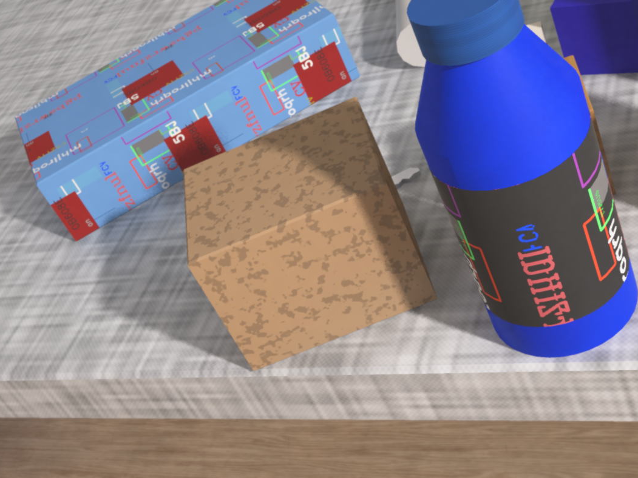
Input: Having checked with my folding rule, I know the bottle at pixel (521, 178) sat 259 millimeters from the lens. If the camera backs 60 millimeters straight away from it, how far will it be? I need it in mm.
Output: 319
